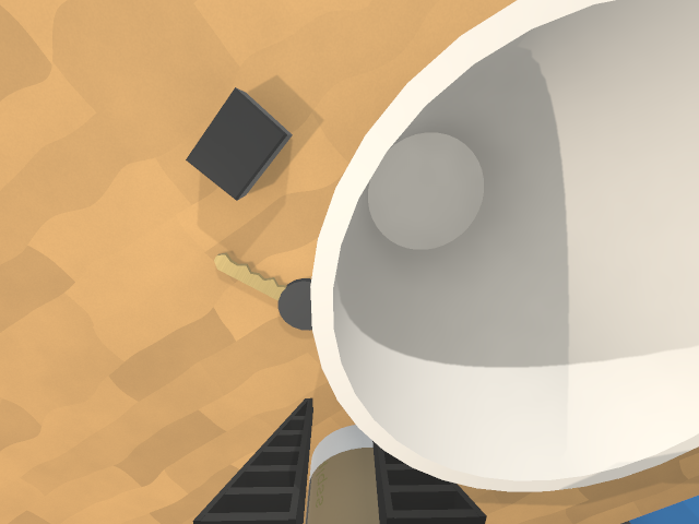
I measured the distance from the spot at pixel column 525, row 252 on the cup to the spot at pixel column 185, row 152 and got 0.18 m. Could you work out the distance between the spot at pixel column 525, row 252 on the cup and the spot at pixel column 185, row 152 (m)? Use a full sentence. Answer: The Euclidean distance from the spot at pixel column 525, row 252 on the cup to the spot at pixel column 185, row 152 measures 0.18 m.
